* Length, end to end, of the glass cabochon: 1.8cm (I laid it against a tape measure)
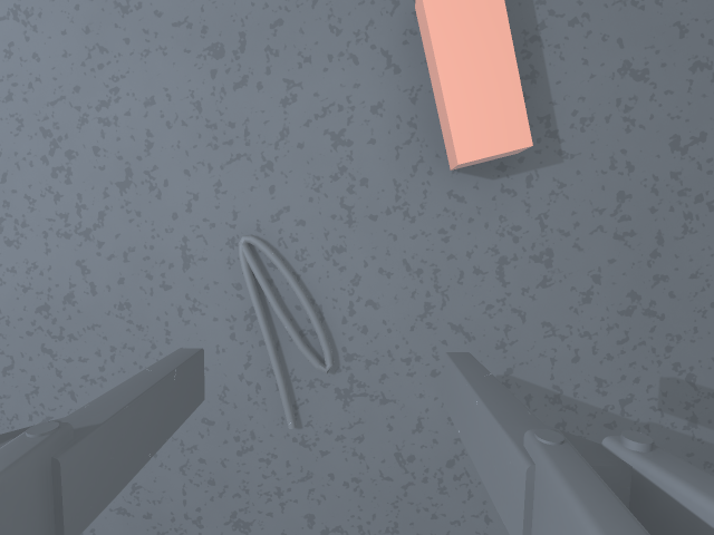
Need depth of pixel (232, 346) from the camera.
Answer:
About 25.5cm
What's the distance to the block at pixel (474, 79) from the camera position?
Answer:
About 20.7cm
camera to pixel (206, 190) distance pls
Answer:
About 24.5cm
